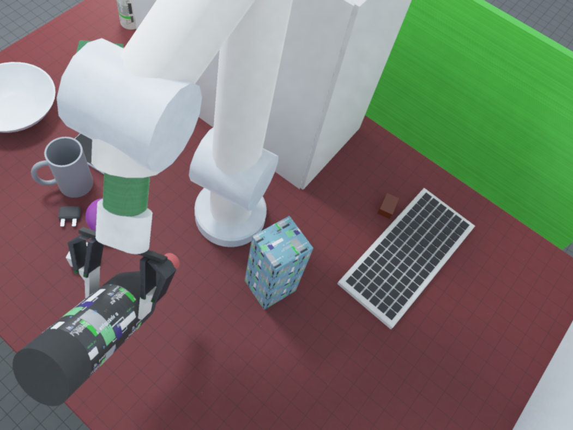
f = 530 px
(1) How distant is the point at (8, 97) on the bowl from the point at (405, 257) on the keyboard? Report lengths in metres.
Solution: 0.918
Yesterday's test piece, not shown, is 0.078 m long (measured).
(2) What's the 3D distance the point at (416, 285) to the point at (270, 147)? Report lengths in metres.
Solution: 0.399
